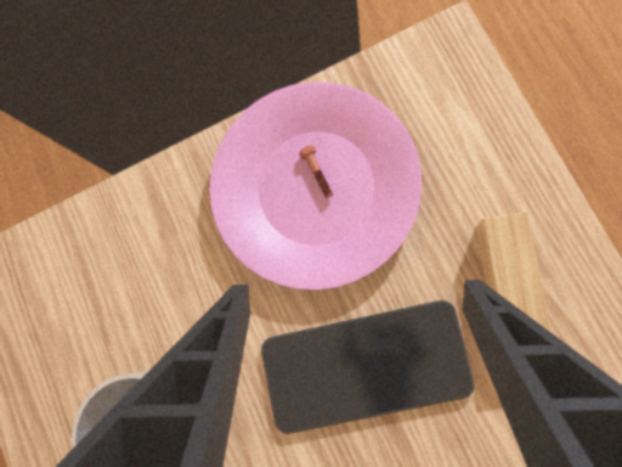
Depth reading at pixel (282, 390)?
44.5 centimetres.
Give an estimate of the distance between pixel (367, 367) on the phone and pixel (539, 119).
Around 100.5 centimetres.
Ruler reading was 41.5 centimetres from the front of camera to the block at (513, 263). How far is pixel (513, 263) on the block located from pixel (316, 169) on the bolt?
Straight line: 16.9 centimetres.
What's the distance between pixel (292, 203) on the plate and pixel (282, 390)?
It comes to 15.1 centimetres.
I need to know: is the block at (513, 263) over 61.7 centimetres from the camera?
nope
